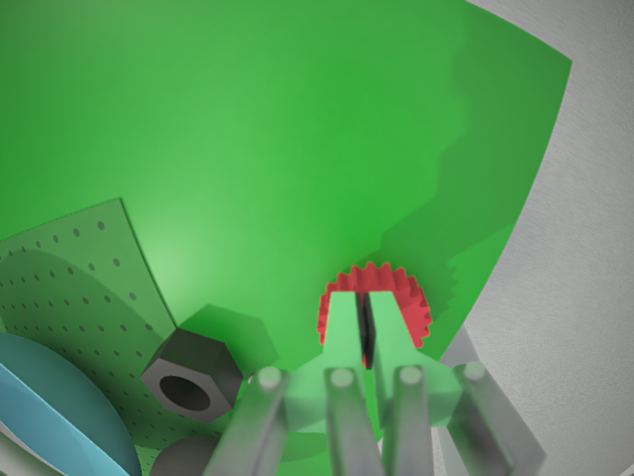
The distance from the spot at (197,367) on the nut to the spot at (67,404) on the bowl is 8 cm.
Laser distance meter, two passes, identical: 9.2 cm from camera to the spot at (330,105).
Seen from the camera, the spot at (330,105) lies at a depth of 9.2 cm.
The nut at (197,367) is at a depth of 11.5 cm.
